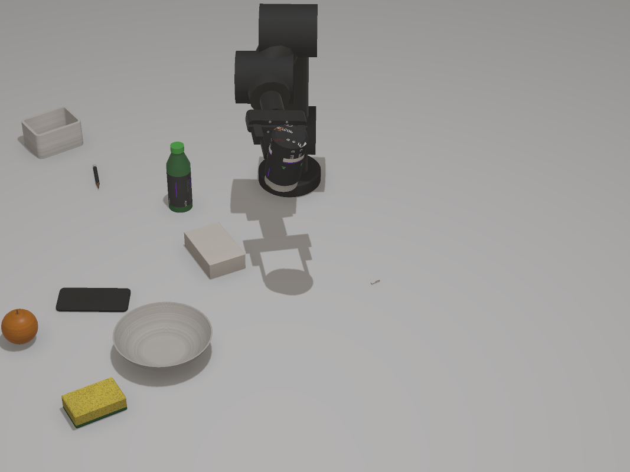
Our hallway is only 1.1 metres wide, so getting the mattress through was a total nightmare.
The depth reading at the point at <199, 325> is 2.6 metres.
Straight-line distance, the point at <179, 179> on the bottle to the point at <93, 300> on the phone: 0.4 metres.
